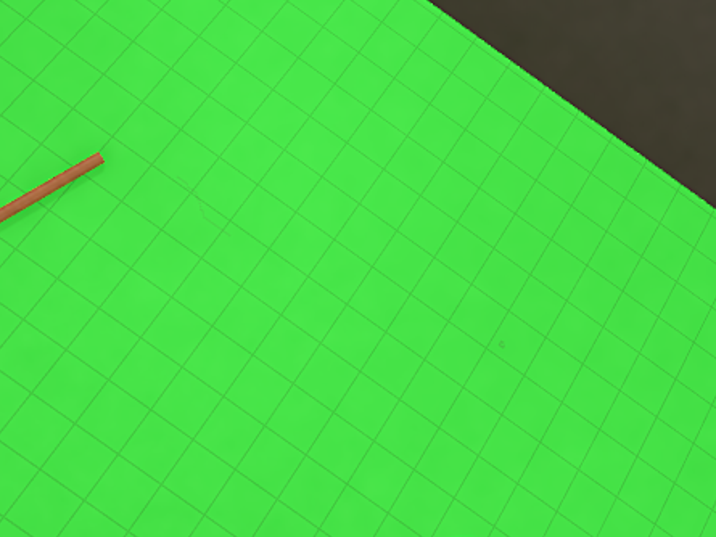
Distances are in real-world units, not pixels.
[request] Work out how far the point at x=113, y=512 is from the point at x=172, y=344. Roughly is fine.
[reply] 4 cm
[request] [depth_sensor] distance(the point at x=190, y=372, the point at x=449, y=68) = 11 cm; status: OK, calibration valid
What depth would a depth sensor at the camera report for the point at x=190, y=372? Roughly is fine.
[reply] 17 cm
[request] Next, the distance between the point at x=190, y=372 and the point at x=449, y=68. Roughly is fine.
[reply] 11 cm
